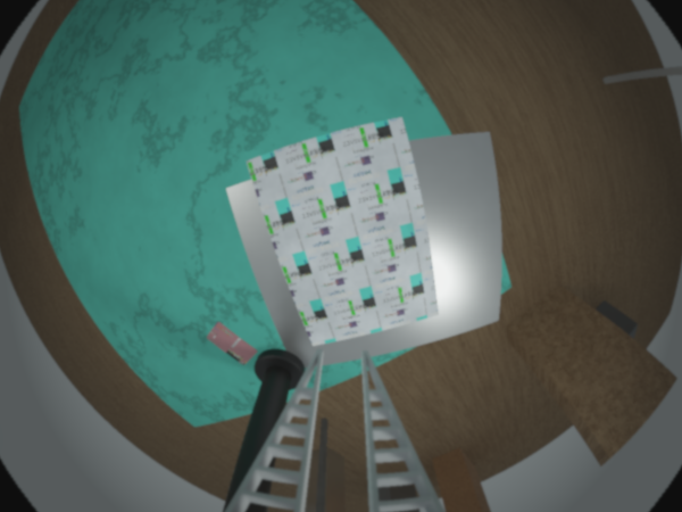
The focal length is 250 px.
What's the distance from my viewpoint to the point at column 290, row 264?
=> Roughly 33.9 cm
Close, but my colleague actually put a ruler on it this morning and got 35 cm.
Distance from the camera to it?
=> 35 cm
